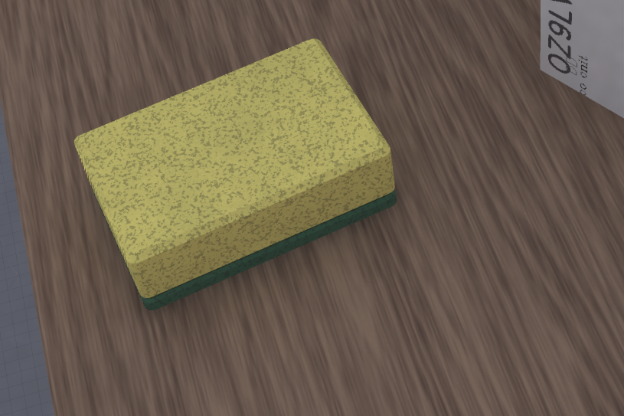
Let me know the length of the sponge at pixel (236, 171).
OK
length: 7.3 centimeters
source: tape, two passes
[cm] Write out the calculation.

Real size ≈ 7.3 cm (as stated)
There's nothing to calculate: the length is 7.3 cm.
